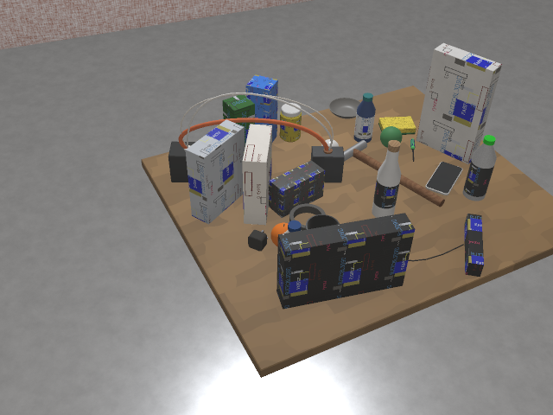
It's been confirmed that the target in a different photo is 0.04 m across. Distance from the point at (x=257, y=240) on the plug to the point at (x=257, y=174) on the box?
0.17 m

